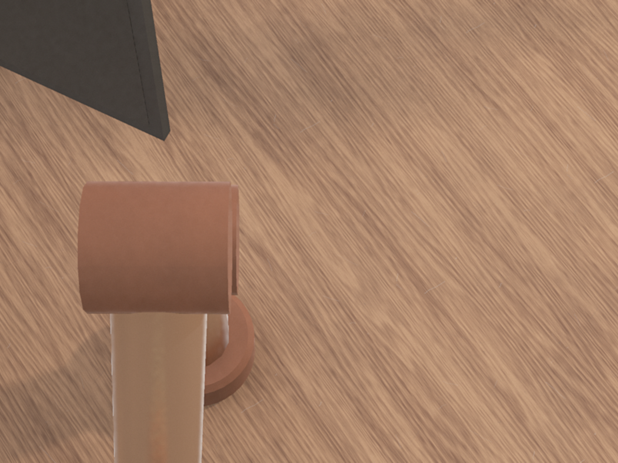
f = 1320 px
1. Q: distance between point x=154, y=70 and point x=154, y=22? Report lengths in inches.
10.6
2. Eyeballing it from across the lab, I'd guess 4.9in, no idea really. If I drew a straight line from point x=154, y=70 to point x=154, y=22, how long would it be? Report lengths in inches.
10.6
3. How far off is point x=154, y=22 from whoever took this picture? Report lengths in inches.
39
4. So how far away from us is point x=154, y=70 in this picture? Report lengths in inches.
28.9
